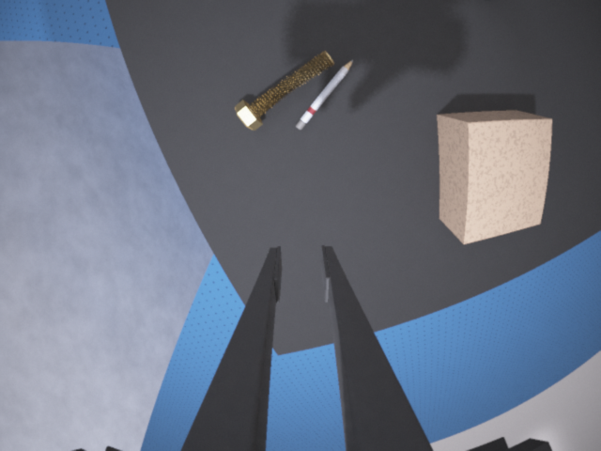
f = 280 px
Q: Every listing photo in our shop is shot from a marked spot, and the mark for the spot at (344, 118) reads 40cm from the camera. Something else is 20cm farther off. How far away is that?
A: 60cm
